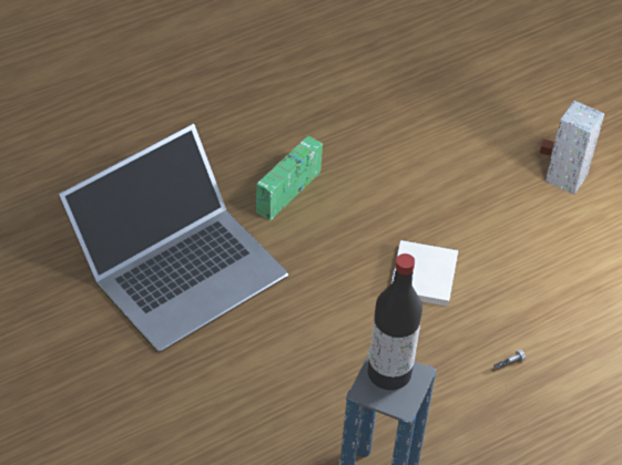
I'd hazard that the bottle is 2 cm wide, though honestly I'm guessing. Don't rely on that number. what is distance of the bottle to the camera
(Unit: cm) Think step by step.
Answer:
Actual size ~ 7.5 cm
Endpoints: (373, 318), (419, 324)
Size in the image = sqrt((419 - 373)**2 + (324 - 318)**2) = 46 px
Focal length ~ 1480 px
Distance from the camera = focal length * actual size / size in the image = 1480 * 7.5 / 46 = 241.3 cm
